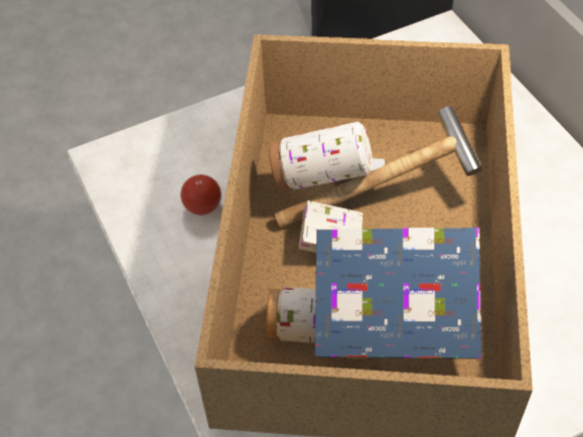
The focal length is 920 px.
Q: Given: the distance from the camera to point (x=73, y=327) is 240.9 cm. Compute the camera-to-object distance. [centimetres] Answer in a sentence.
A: The stated value is 240.9 centimeters.
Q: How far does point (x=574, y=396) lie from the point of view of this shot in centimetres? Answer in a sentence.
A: It's 124.6 centimeters away.
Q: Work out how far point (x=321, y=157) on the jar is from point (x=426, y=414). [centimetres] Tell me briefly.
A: 41.5 centimeters
